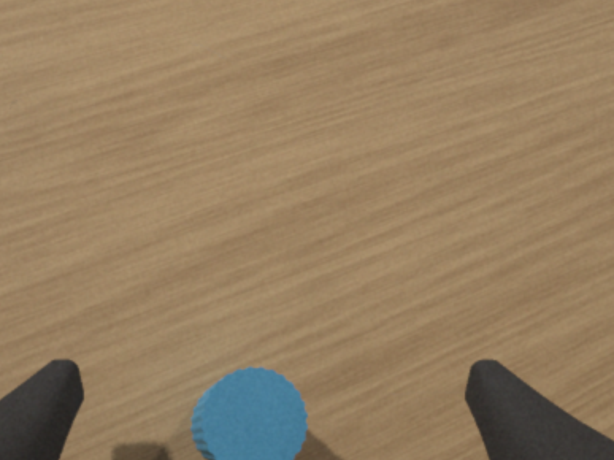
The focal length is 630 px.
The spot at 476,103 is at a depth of 7.4 in.
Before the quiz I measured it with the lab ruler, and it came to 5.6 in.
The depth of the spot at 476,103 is 5.6 in.
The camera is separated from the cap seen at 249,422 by 3.5 in.
